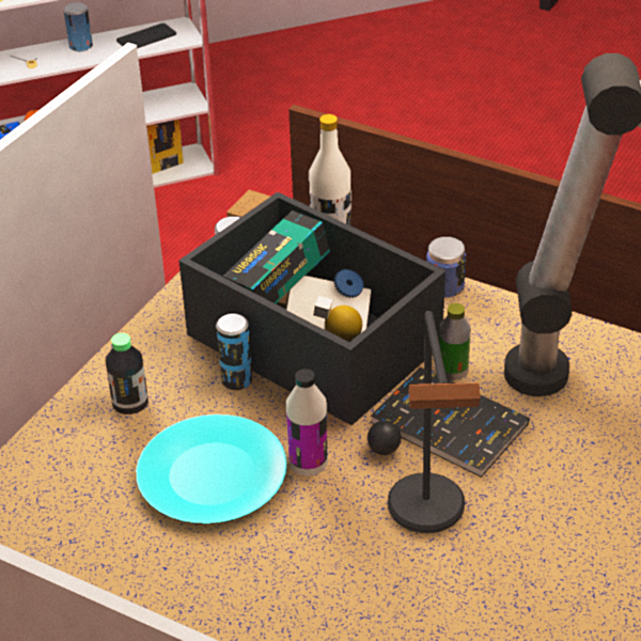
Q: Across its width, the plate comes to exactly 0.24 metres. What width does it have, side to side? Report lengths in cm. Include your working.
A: True size = 24.0 cm (given)
No estimate is needed, so the answer is 24.0 cm.
